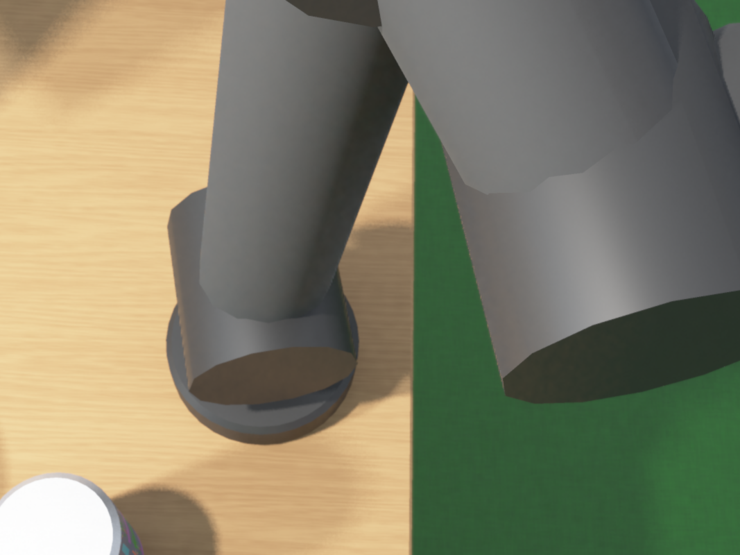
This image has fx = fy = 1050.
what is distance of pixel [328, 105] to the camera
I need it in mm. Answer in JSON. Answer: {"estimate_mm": 373}
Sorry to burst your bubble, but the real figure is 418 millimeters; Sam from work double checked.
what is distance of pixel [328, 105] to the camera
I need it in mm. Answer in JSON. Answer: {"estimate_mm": 418}
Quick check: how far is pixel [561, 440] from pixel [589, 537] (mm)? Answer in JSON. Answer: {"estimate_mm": 163}
